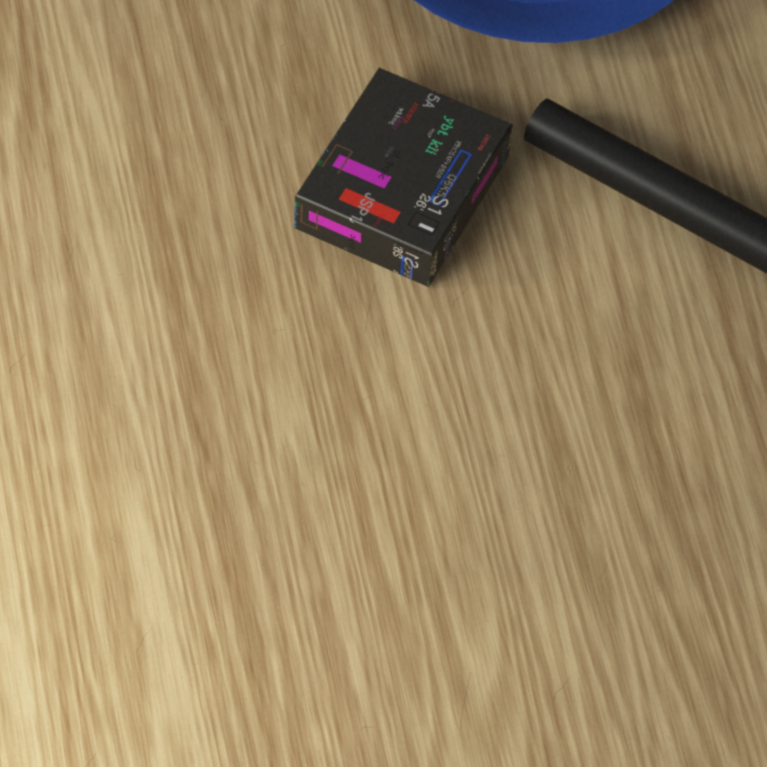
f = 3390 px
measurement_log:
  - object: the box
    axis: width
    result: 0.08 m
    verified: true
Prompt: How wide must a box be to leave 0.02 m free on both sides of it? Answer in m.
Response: 0.12 m.

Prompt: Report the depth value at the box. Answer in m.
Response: Roughly 1.69 m.

